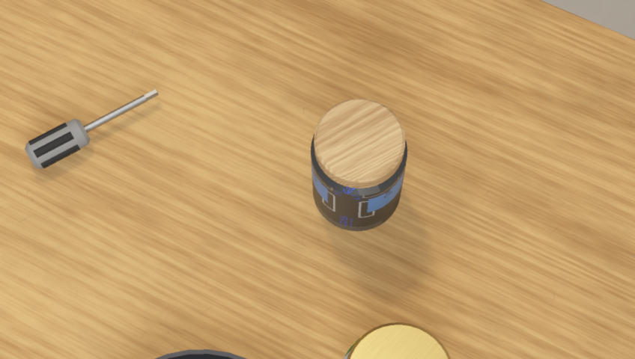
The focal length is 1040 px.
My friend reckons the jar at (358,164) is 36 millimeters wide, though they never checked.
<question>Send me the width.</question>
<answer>~62 millimeters</answer>
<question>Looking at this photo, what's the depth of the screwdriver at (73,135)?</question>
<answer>~763 millimeters</answer>
